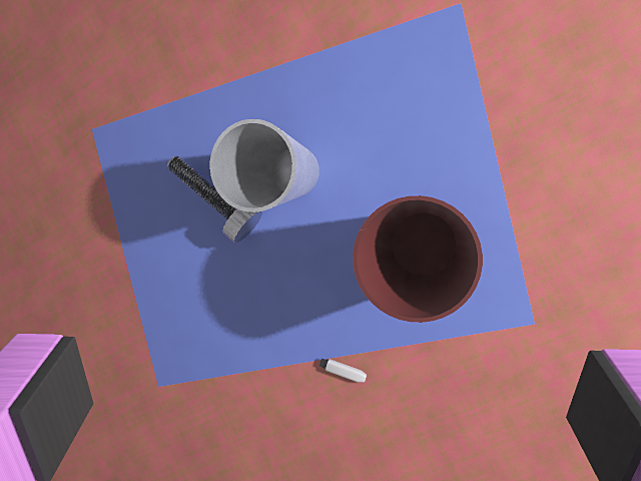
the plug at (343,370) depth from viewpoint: 46.4 cm
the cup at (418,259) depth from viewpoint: 44.2 cm
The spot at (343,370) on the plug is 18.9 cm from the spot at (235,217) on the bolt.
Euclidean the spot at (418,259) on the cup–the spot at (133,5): 40.7 cm
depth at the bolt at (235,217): 49 cm
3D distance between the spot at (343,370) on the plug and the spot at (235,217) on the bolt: 18.9 cm
